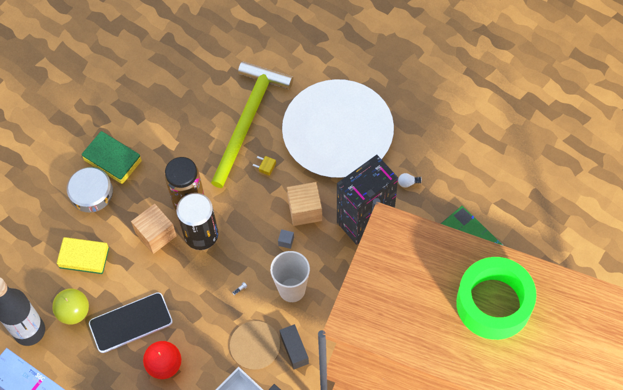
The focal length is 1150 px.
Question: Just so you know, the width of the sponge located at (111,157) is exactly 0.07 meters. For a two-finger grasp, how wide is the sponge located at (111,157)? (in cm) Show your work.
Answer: Physical size ≈ 7.0 cm (as stated)
So the width is 7.0 cm.
